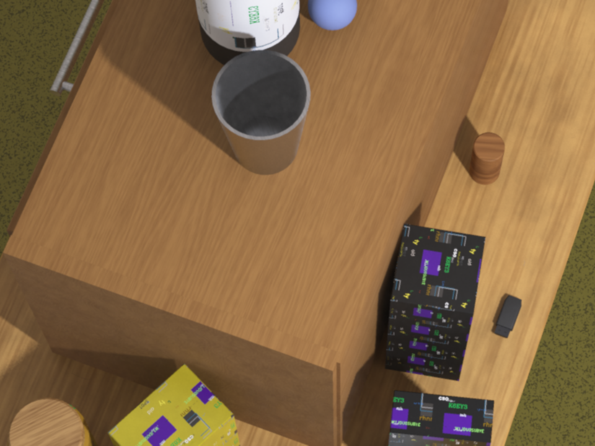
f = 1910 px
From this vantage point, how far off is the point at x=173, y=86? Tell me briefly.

The distance from the camera to the point at x=173, y=86 is 1.67 m.

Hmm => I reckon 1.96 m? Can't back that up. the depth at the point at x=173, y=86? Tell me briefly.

Along the camera's viewing axis, the point at x=173, y=86 is 1.67 m out.

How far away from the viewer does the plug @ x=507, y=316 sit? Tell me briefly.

Relative to the camera, the plug @ x=507, y=316 sits at a depth of 1.89 m.

